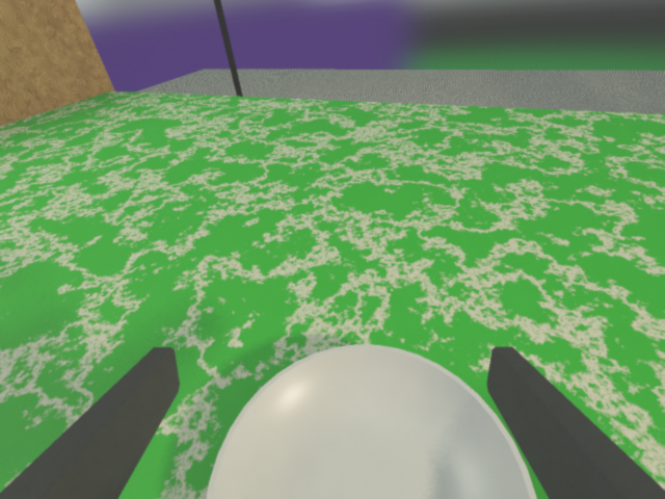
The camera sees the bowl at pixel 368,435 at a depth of 212 mm.
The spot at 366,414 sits 222 mm from the camera.
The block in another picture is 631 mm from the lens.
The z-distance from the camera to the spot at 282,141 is 627 mm.
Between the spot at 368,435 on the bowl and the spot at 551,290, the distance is 199 mm.
